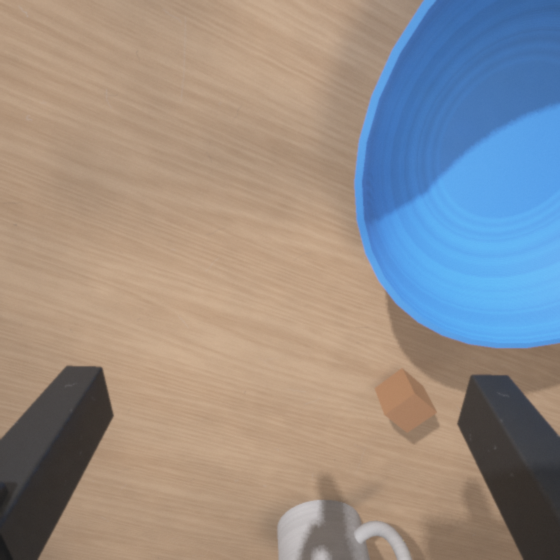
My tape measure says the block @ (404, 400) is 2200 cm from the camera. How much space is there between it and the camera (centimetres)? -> 2200 cm can't be right. It looks like about 24.7 cm.
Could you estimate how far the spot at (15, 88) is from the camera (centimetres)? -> 17.9 cm
